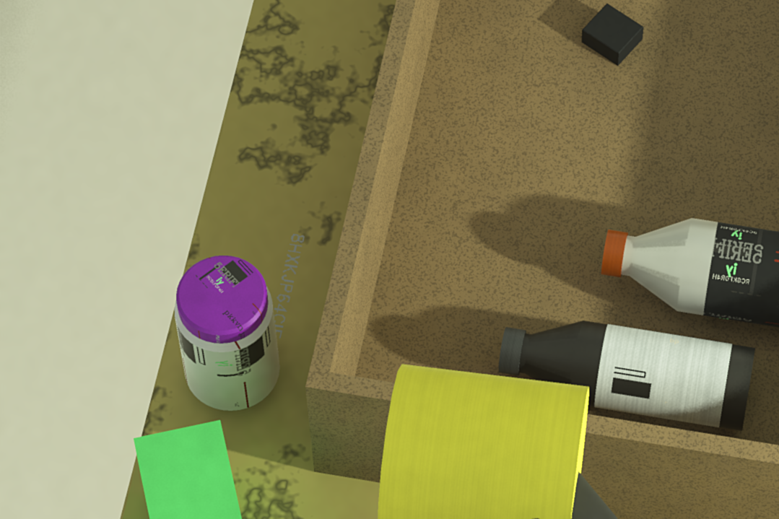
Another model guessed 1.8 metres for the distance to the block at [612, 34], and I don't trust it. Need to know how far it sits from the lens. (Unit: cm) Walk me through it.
Physical size: about 3.5 cm
Edge pixels: (591, 20), (633, 48)
Apparent size = sqrt((633 - 591)^2 + (48 - 20)^2) = 50 px
Focal length: about 3160 px
Distance from the camera = focal length * physical size / apparent size = 3160 * 3.5 / 50 = 221.2 cm
